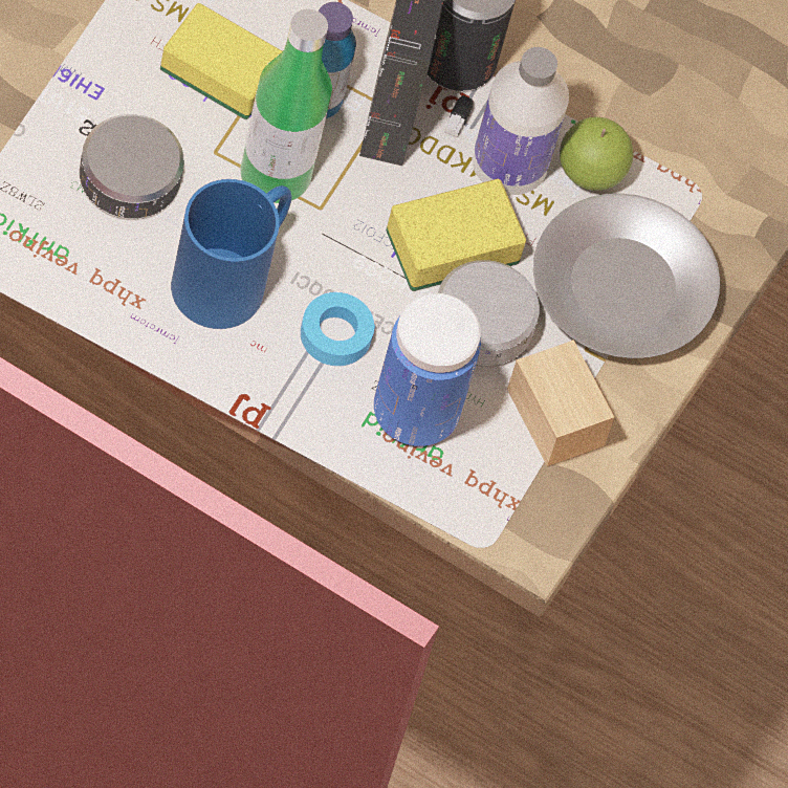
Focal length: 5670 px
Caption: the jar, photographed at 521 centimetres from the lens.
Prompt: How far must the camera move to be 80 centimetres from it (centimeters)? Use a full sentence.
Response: That would be 441 centimetres.

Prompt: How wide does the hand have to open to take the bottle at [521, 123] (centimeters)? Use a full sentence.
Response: In reality, the bottle at [521, 123] is 7 centimetres wide.

